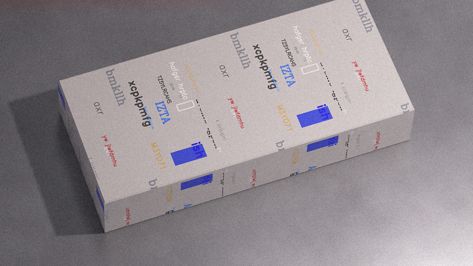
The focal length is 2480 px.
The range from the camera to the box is 1.44m.
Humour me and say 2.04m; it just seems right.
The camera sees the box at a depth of 1.44m.
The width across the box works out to 0.09m.
